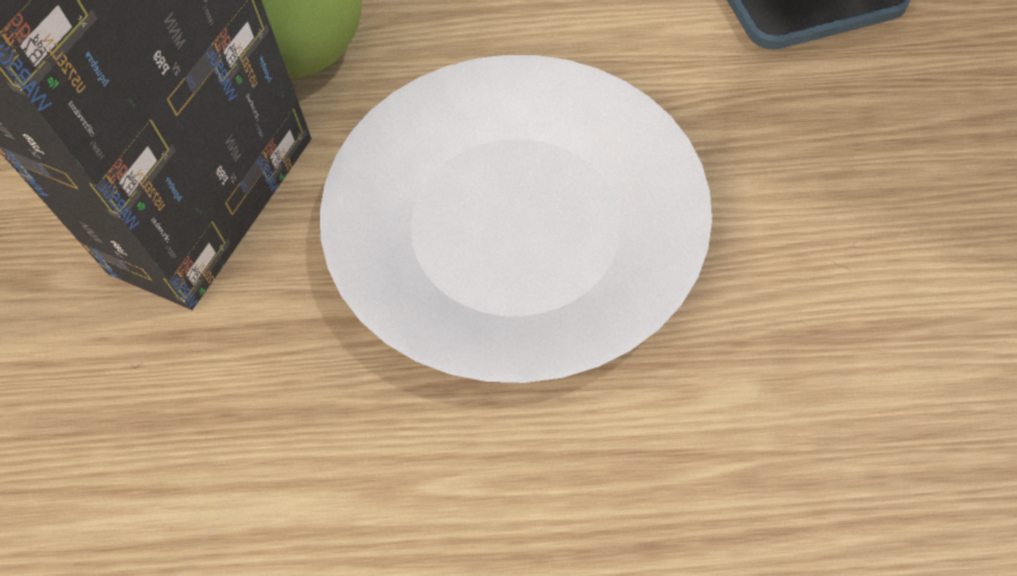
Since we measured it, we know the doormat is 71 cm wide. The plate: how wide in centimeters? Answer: Approximately 14.7 centimetres
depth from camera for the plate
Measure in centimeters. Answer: Approximately 34.2 centimetres
